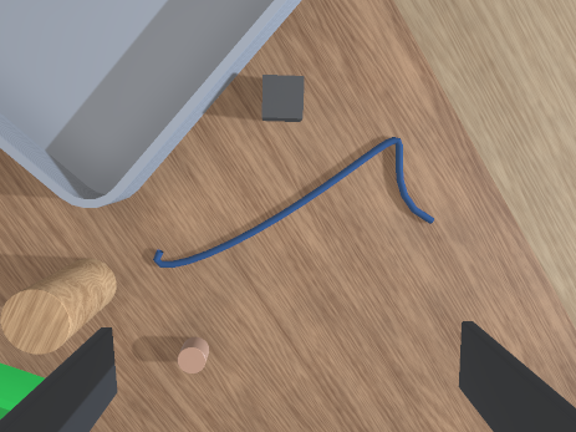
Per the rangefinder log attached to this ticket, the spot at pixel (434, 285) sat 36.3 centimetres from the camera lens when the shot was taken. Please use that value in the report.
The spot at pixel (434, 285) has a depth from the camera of 36.3 centimetres.
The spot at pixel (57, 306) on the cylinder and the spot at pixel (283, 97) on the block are 21.6 centimetres apart.
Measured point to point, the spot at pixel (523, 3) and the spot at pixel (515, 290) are 87.5 centimetres apart.
